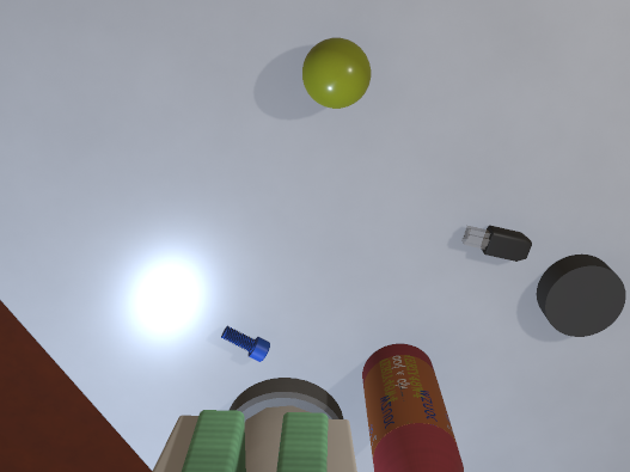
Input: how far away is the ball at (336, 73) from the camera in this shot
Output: around 13.9in
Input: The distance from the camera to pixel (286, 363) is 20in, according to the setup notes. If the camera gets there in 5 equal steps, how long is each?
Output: 4in
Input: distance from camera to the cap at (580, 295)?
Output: around 18.3in
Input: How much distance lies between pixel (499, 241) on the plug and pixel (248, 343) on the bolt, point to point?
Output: around 7.8in
